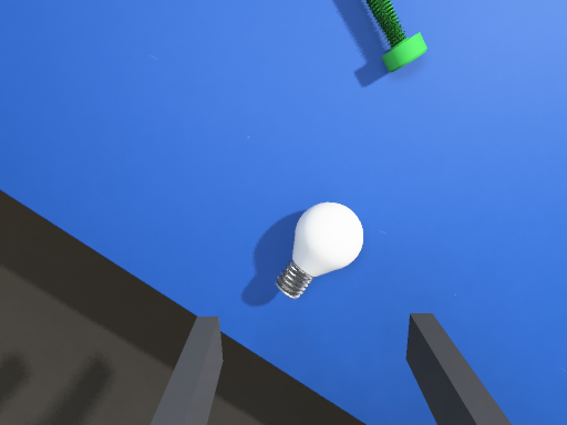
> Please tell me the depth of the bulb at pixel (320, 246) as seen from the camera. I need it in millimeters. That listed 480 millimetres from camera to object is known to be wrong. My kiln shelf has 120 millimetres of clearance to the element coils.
263 millimetres
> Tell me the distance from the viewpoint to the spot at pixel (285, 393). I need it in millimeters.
685 millimetres
